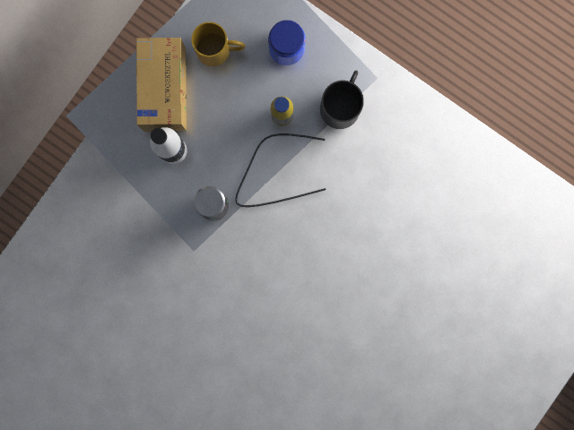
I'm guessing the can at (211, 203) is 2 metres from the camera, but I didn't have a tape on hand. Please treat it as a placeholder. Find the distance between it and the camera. ~1.83 metres.
